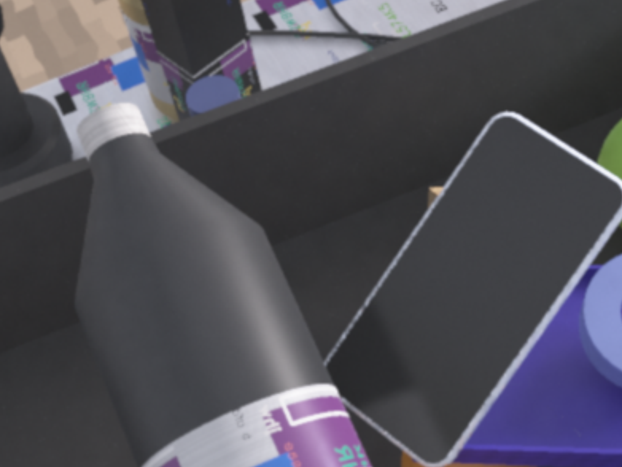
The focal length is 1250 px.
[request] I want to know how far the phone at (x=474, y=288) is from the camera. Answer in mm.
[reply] 566 millimeters
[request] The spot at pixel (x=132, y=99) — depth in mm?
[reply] 861 millimeters
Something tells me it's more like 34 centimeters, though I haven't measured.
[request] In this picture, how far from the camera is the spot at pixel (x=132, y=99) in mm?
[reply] 861 millimeters
